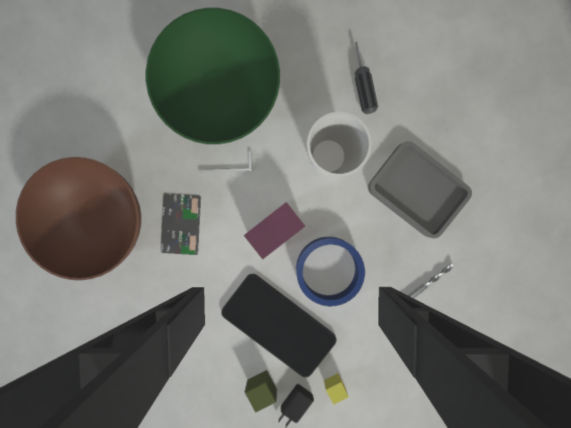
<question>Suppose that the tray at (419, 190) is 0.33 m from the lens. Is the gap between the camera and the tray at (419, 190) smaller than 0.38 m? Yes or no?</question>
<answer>Yes</answer>
